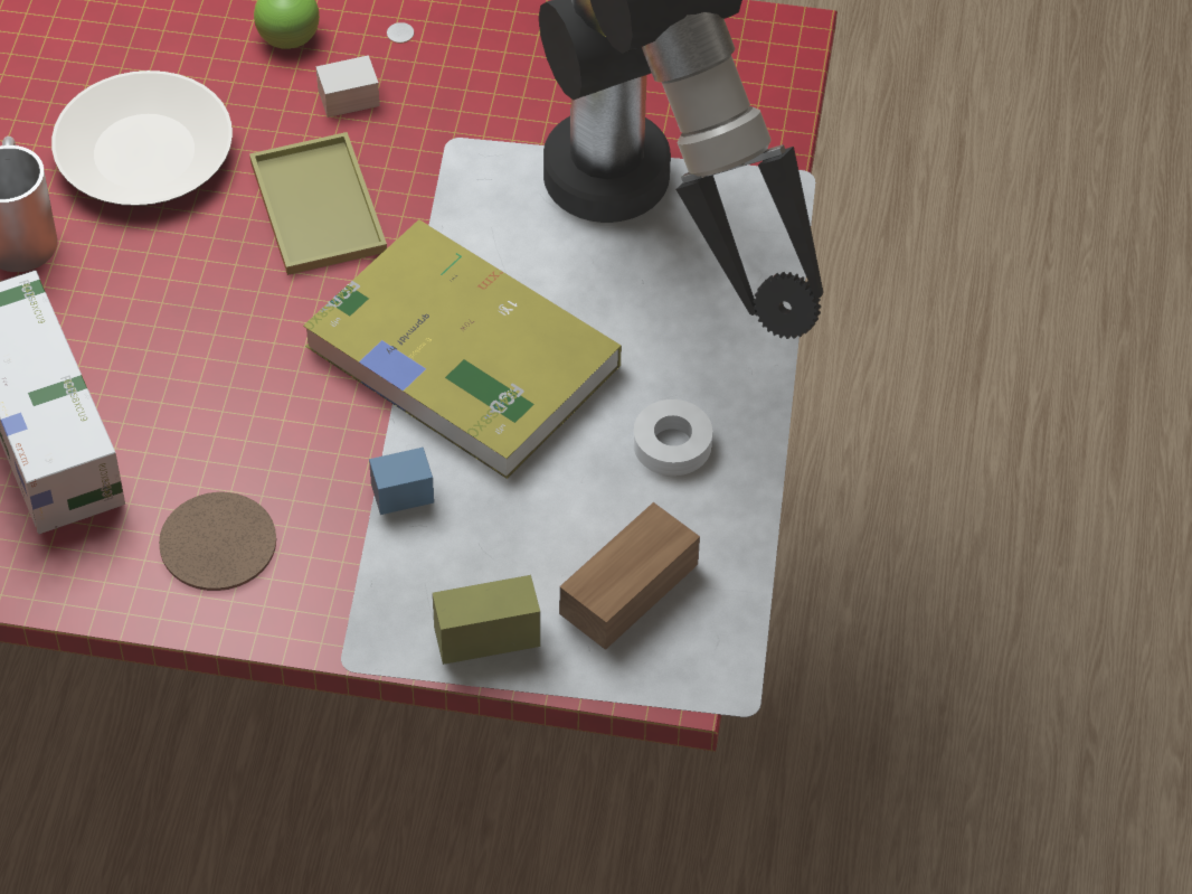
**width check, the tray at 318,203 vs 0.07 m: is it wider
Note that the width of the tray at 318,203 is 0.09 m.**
Yep

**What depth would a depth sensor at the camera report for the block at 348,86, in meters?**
About 2.67 m

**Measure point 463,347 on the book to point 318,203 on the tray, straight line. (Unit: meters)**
About 0.22 m

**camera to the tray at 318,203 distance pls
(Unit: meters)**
About 2.63 m

